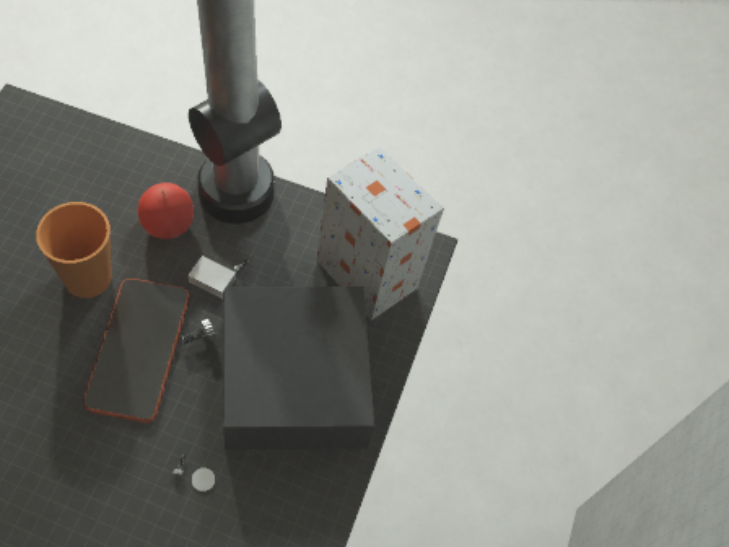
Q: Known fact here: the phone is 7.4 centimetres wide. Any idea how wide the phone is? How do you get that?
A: Real span ≈ 7.4 cm (from the question)
No estimate is needed, so the answer is 7.4 cm.
